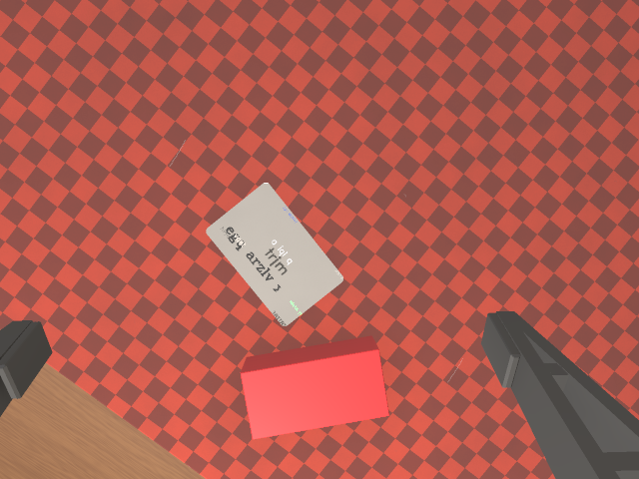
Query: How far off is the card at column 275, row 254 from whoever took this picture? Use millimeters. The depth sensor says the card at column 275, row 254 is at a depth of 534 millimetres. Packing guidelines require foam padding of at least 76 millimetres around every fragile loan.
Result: 534 millimetres
